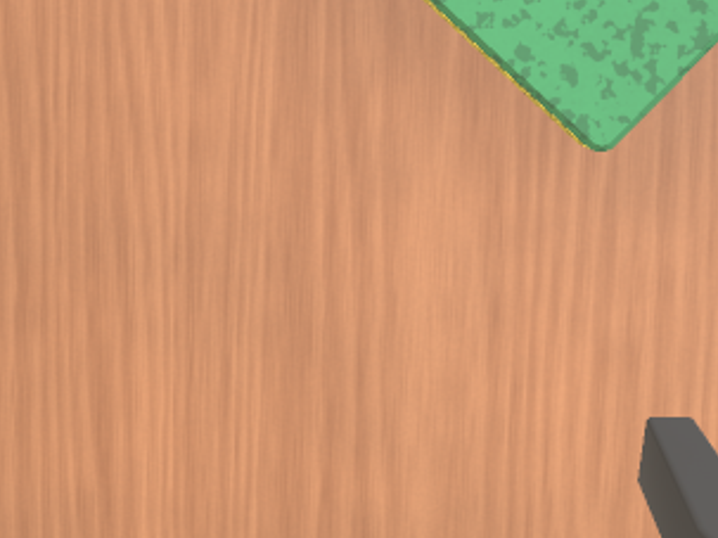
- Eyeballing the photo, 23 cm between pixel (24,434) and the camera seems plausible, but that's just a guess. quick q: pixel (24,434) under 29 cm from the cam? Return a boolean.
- true
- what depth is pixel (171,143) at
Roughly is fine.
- roughly 19 cm
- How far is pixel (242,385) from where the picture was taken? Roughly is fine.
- roughly 20 cm
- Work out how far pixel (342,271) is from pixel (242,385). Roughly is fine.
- roughly 3 cm
